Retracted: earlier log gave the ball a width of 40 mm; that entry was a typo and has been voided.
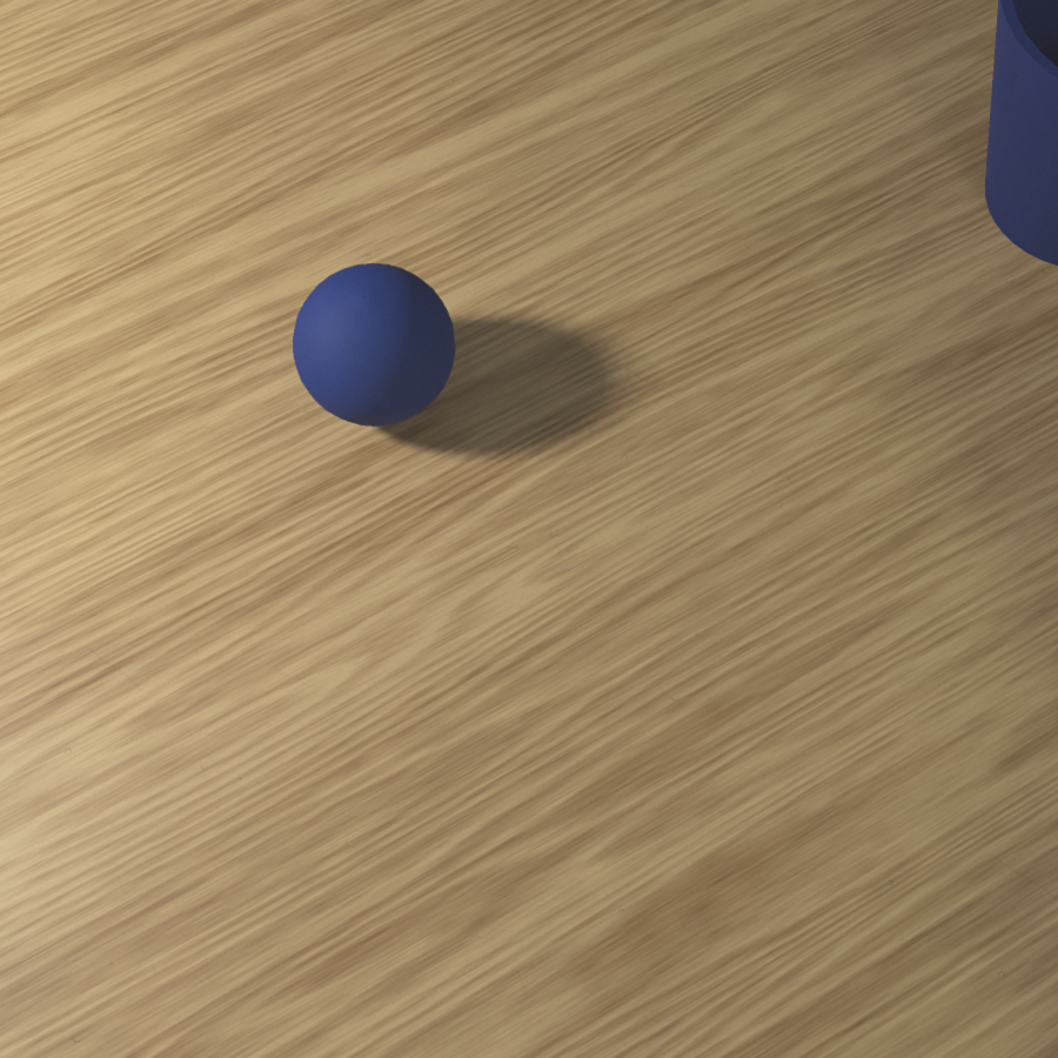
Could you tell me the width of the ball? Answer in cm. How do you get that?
Distance ≈ 45.5 cm
Opposite edges: (293, 345), (454, 345)
Size in the image = 454 - 293 = 161 px
Focal length ≈ 1760 px
True size = distance * size in the image / focal length = 45.5 * 161 / 1760 = 4.2 cm
